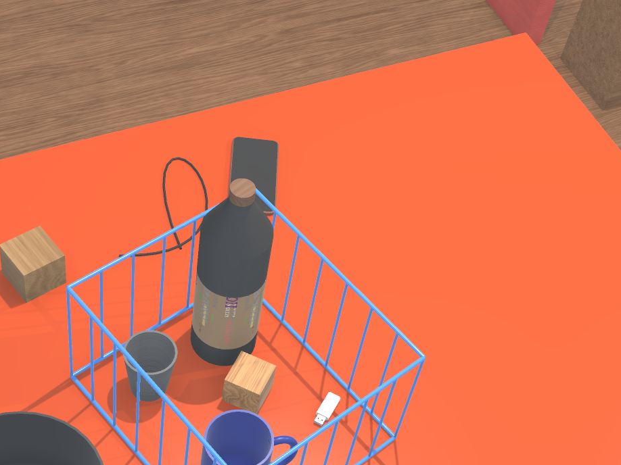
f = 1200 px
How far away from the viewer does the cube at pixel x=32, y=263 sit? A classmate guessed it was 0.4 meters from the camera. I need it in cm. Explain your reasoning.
True size ~ 8.3 cm
Edge pixels: (6, 277), (59, 249)
Size in pixels = sqrt((59 - 6)**2 + (277 - 249)**2) = 60 px
Distance = focal length * true size / size in pixels = 1200 * 8.3 / 60 = 166.0 cm
